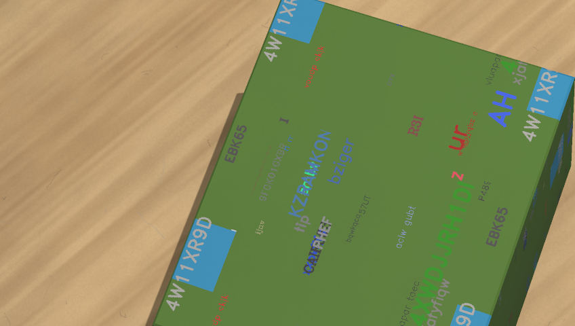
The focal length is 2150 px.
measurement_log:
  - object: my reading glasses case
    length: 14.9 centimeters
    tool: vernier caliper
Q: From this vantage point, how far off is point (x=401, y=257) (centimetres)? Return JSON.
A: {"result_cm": 73.7}
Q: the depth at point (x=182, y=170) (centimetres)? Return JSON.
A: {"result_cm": 86}
